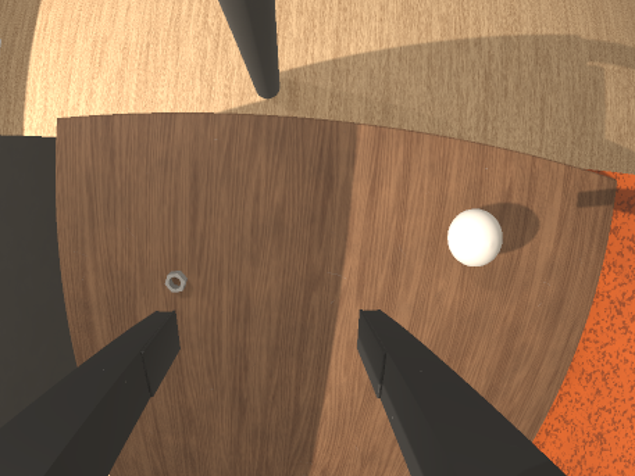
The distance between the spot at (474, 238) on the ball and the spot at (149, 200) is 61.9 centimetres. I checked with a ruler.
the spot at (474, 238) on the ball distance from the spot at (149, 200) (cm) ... 61.9
